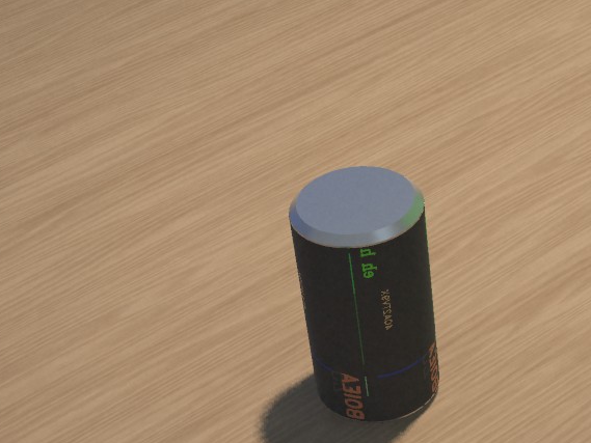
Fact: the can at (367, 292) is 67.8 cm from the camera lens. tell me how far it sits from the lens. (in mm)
678 millimeters
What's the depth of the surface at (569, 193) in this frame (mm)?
approx. 894 millimeters
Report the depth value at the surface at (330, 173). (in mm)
approx. 711 millimeters
